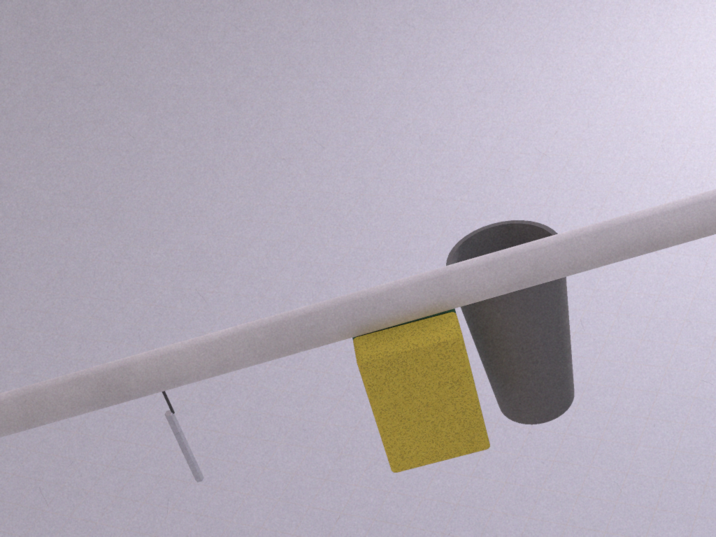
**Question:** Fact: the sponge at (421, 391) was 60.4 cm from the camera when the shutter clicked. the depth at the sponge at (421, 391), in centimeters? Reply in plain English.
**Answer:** From what you told me, 60.4 cm.

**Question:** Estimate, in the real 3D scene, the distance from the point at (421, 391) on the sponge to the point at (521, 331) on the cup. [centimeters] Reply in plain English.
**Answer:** 5.9 cm

